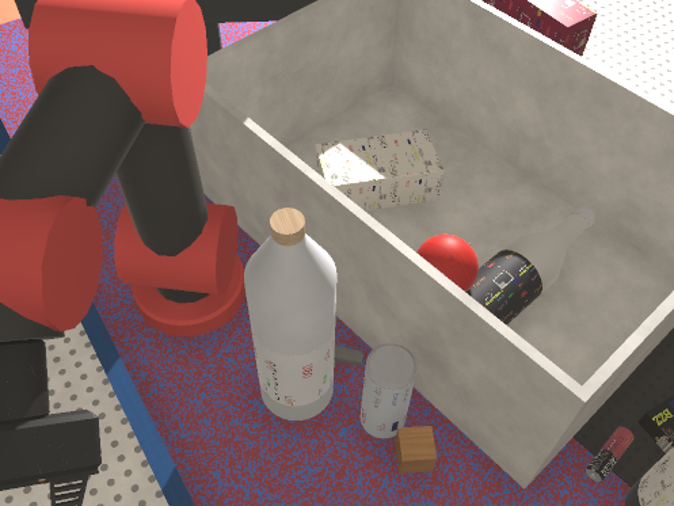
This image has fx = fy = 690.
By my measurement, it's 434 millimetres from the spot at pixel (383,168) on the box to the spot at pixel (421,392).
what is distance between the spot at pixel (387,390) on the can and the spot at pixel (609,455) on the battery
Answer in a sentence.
Taking depth into account, the spot at pixel (387,390) on the can and the spot at pixel (609,455) on the battery are 375 millimetres apart.
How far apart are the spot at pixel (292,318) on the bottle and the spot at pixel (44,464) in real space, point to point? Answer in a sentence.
The segment joining the spot at pixel (292,318) on the bottle and the spot at pixel (44,464) has a length of 318 millimetres.
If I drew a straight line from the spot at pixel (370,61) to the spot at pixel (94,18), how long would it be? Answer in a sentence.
As the crow flies, the spot at pixel (370,61) to the spot at pixel (94,18) is 822 millimetres.
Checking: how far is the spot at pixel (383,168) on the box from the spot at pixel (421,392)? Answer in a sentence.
The straight-line distance between the spot at pixel (383,168) on the box and the spot at pixel (421,392) is 434 millimetres.
